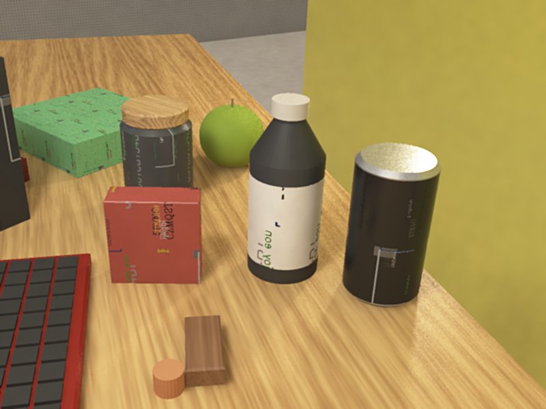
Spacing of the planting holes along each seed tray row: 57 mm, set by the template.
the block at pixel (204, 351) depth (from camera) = 425 mm.
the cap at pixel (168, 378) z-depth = 401 mm.
